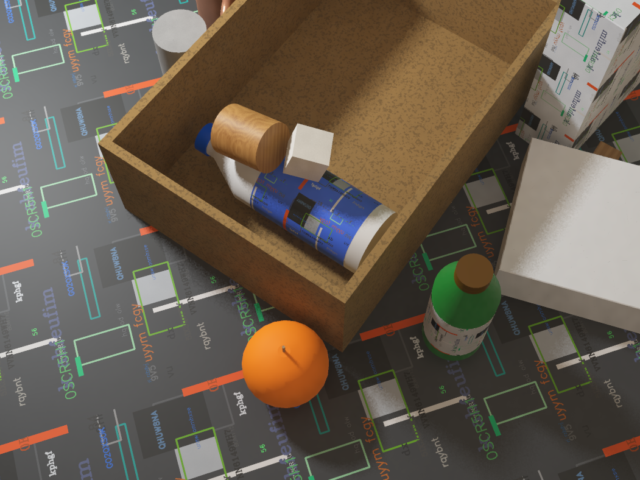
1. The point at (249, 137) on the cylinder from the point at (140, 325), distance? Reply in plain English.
I get 0.205 metres.
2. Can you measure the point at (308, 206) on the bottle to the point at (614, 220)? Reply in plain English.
I'd say 0.285 metres.
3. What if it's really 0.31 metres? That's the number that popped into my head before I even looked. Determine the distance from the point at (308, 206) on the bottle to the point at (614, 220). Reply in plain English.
About 0.285 metres apart.
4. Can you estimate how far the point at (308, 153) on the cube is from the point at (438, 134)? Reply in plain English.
About 0.2 metres.
